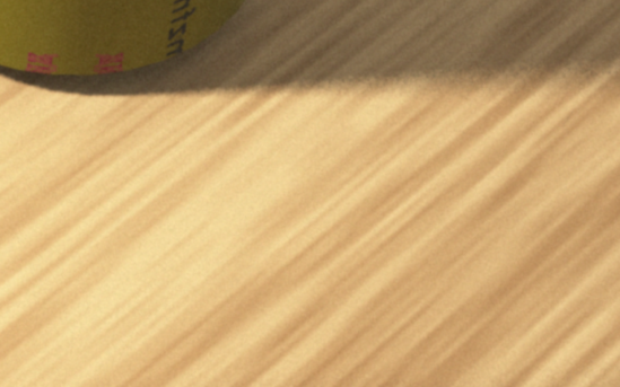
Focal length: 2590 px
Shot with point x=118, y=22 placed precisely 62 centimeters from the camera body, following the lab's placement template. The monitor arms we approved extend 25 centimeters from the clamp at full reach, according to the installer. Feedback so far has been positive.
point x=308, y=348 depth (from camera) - 59.9 centimeters.
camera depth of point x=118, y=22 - 62 centimeters.
